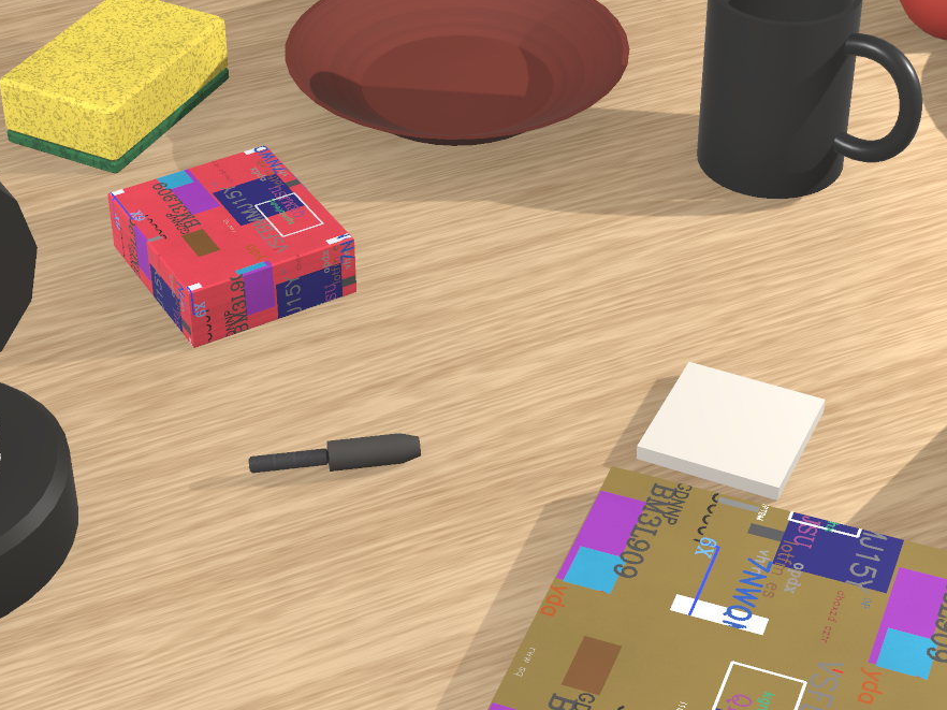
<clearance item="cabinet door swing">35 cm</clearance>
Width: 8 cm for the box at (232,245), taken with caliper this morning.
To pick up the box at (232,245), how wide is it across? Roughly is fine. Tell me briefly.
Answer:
Based on your figure, 8 cm.
